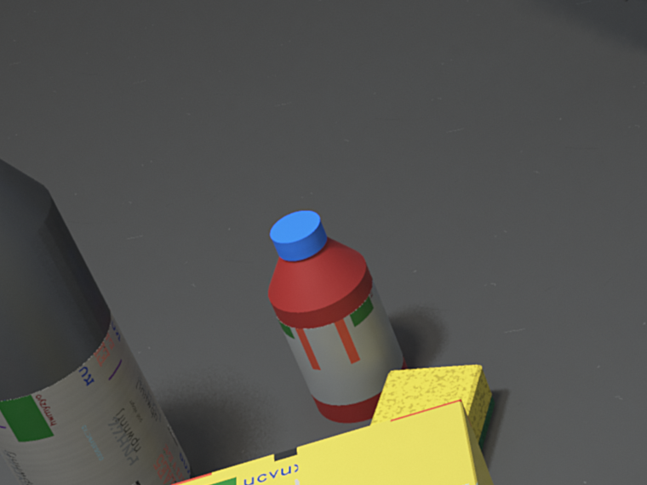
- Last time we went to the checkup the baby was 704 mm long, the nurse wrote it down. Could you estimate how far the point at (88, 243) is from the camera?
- The point at (88, 243) is at a depth of 1281 mm.
